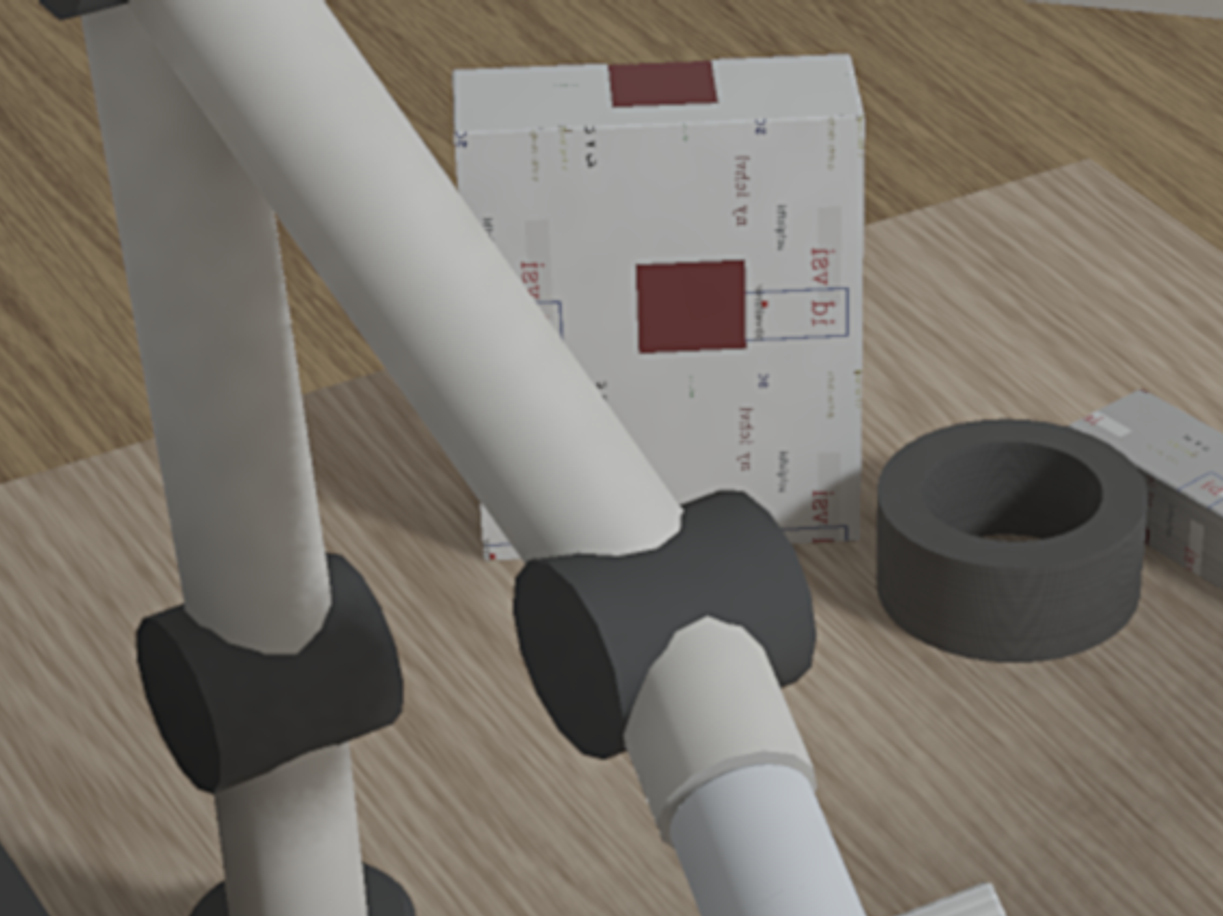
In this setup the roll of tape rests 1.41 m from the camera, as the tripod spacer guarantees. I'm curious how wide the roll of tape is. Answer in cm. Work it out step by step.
Depth ~ 141.0 cm (as stated)
Edge pixels: (878, 541), (1144, 541)
Apparent size = 1144 - 878 = 266 px
Focal length ~ 3420 px
Real size = depth * apparent size / focal length = 141.0 * 266 / 3420 = 11.0 cm
